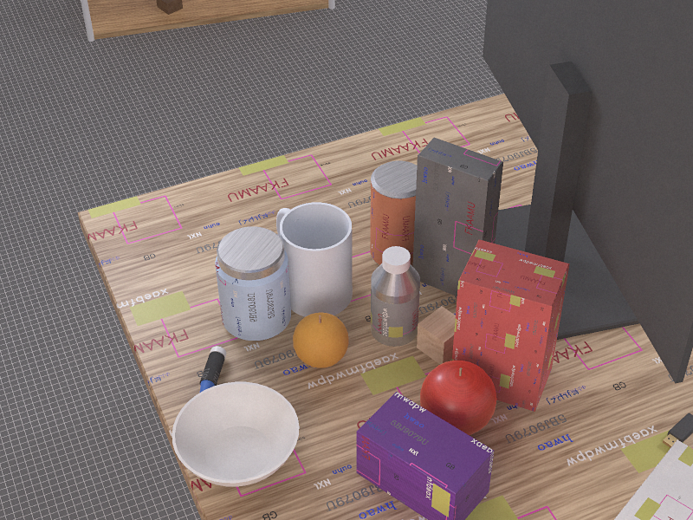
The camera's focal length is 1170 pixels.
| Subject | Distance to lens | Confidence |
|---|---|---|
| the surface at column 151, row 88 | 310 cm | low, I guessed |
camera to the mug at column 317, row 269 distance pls about 129.7 cm
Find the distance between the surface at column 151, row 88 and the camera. about 273.4 cm
